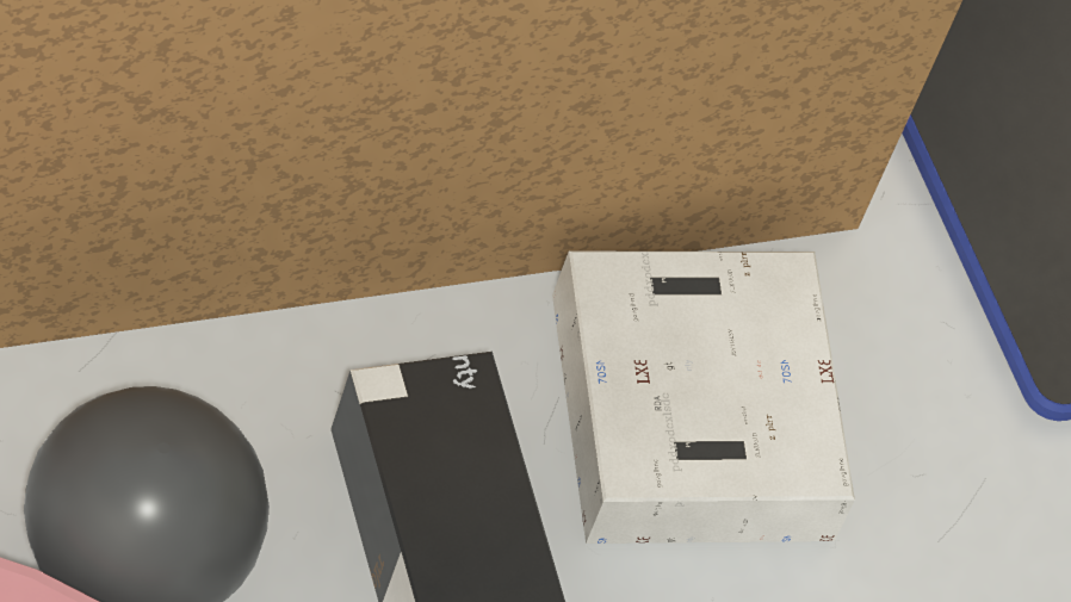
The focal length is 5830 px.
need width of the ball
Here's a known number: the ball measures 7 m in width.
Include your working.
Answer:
7 m can't be right, so I'll go by the picture.
Distance: about 158.0 cm
Edge pixels: (45, 440), (255, 564)
Size in pixels = sqrt((255 - 45)^2 + (564 - 440)^2) = 244 px
True size = distance * size in pixels / focal length = 158.0 * 244 / 5830 = 6.6 cm
